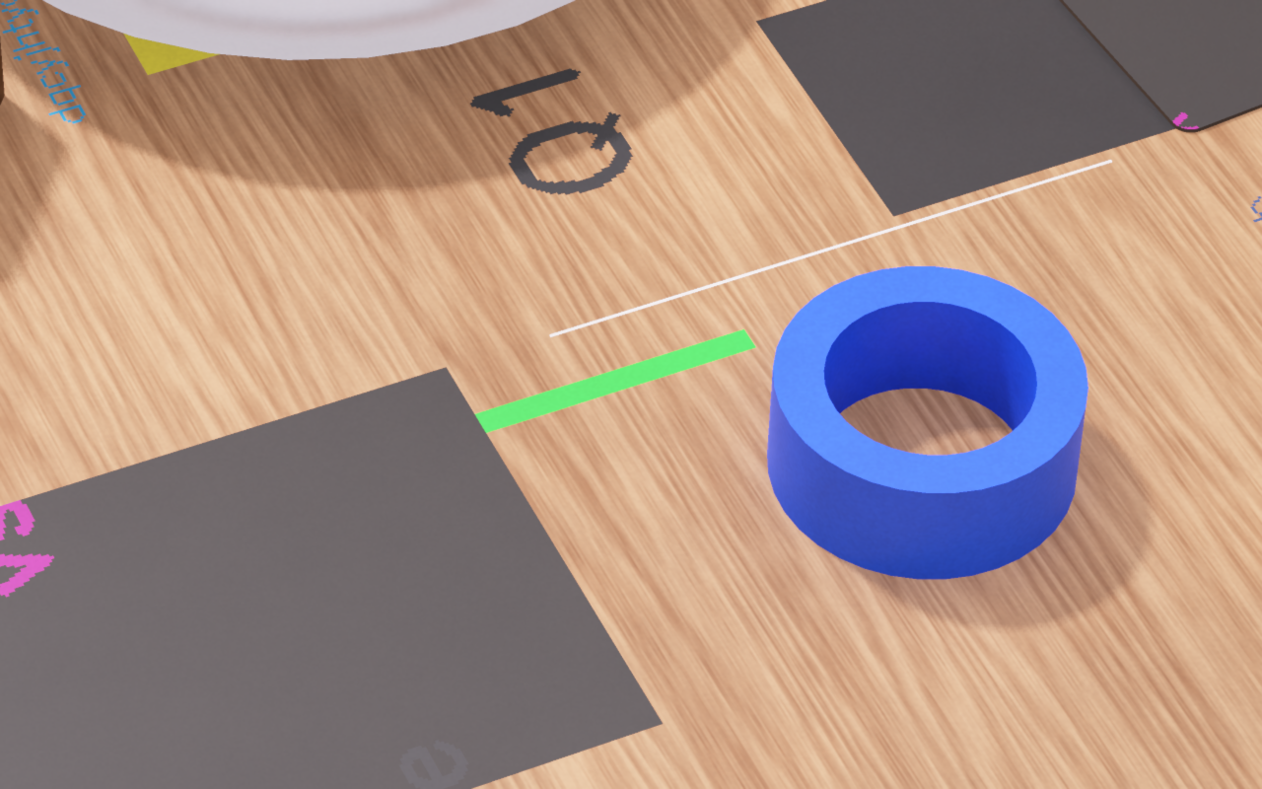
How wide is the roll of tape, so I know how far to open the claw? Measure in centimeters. Around 4.6 centimeters.
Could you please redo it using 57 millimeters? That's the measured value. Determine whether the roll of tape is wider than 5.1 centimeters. Yes.
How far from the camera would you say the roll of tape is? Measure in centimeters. Around 96.8 centimeters.
